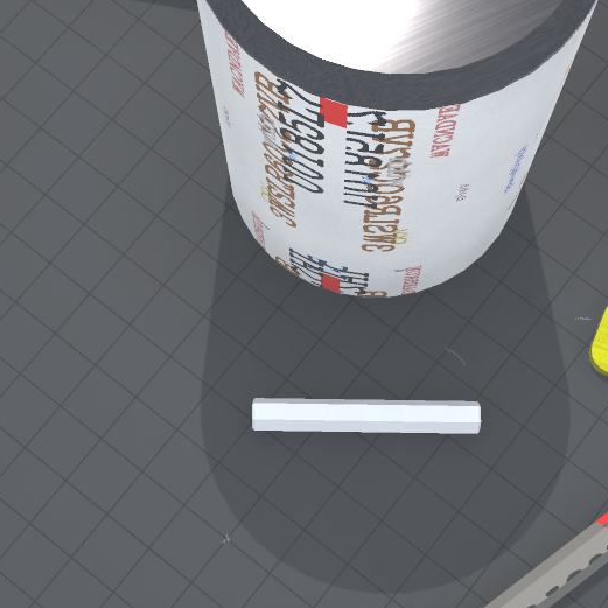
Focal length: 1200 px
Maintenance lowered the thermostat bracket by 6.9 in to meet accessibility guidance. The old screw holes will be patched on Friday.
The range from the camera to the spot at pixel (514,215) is 12.1 in.
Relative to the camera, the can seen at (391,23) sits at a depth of 7.9 in.
